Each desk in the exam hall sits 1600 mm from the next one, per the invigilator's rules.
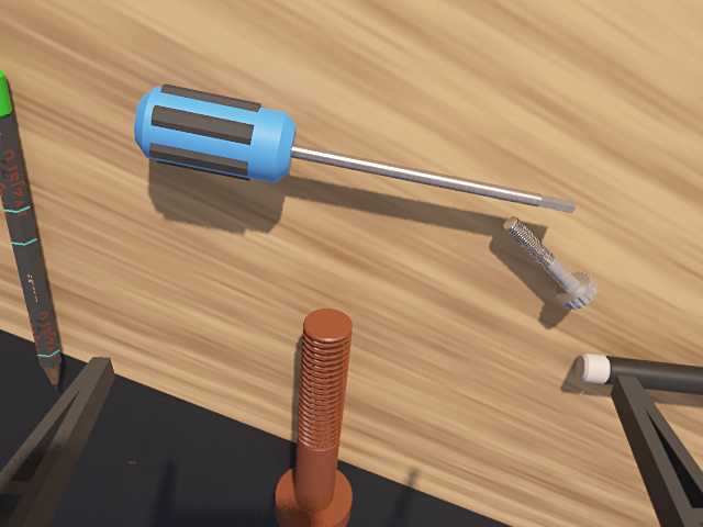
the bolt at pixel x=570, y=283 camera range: 192 mm
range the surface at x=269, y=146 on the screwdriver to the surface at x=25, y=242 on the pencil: 90 mm
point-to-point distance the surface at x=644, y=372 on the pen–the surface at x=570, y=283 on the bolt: 48 mm
